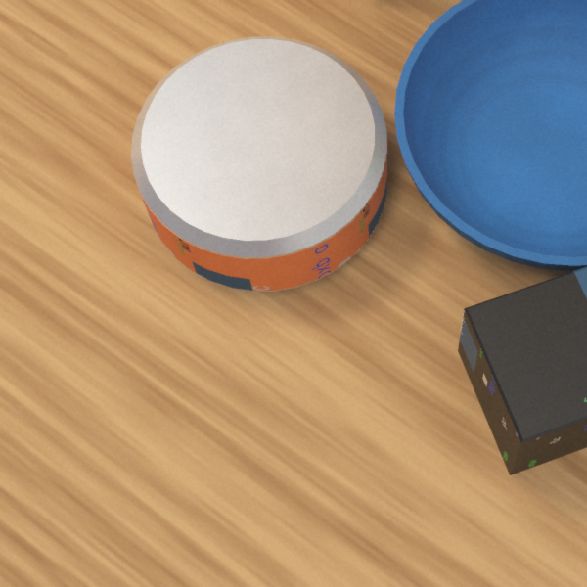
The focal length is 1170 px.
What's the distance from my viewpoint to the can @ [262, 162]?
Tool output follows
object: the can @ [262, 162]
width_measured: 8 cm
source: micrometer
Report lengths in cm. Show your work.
Real size = 8.0 cm, as given
Edges: (132, 163), (386, 163)
Apparent size = 386 − 132 = 254 px
Distance = focal length × real size / apparent size = 1170 × 8.0 / 254 = 36.9 cm
